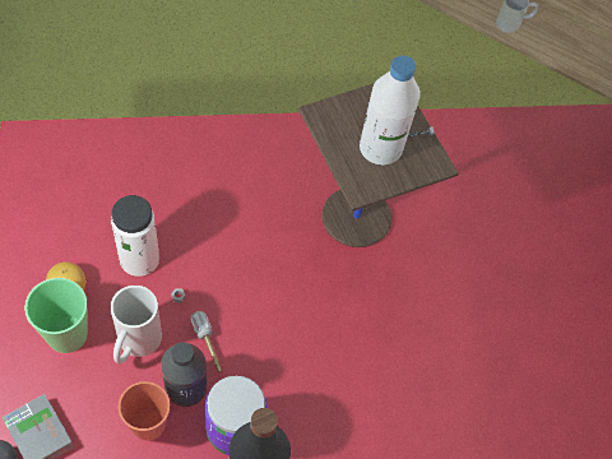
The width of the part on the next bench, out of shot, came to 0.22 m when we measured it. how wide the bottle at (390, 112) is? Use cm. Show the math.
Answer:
Depth ≈ 116.5 cm
Endpoints: (369, 103), (413, 116)
Size in the image = √((413 - 369)² + (116 - 103)²) = 46 px
Focal length ≈ 900 px
Real size = depth · size in the image / focal length = 116.5 · 46 / 900 = 6.0 cm
